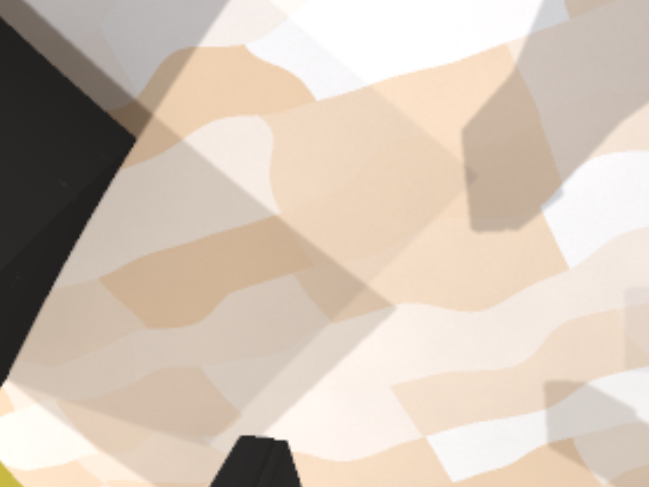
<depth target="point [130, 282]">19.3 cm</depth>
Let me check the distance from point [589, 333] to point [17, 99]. 13.8 cm
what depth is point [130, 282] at No need to estimate: it's 19.3 cm.
